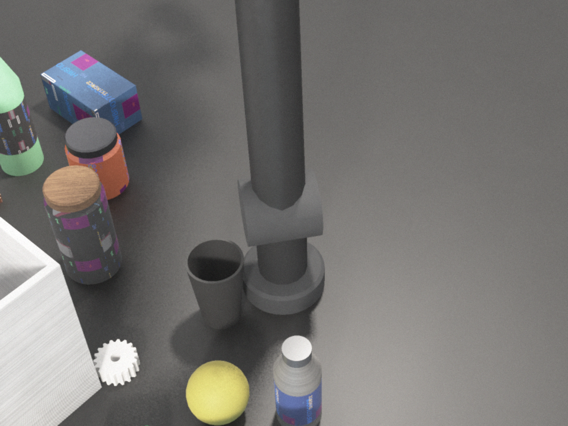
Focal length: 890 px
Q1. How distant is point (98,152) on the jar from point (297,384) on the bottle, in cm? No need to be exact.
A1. 43cm

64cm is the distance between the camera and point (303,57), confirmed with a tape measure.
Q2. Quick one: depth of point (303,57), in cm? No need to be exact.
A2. 64cm

